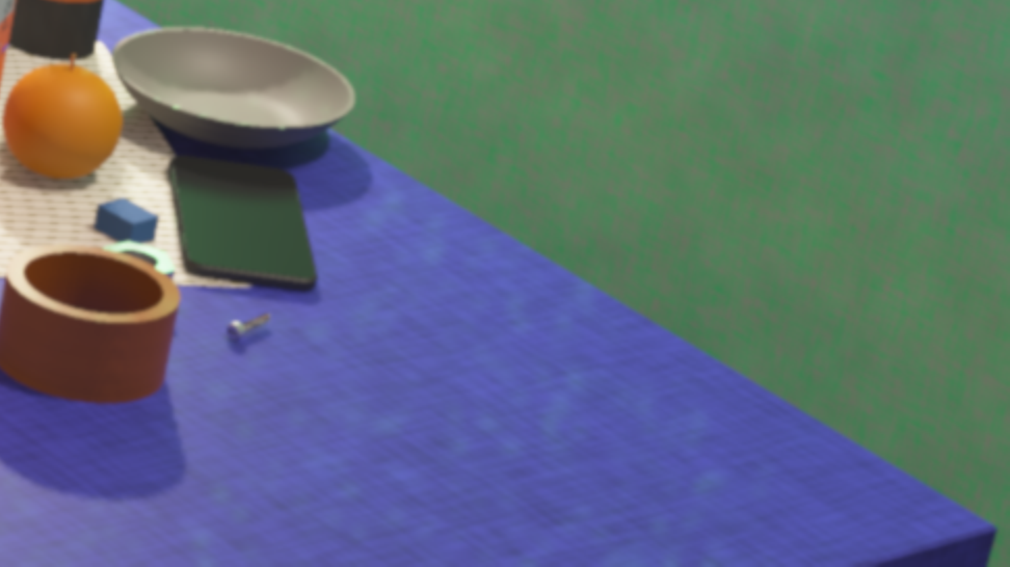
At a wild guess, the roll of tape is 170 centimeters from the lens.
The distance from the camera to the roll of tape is 225 centimeters.
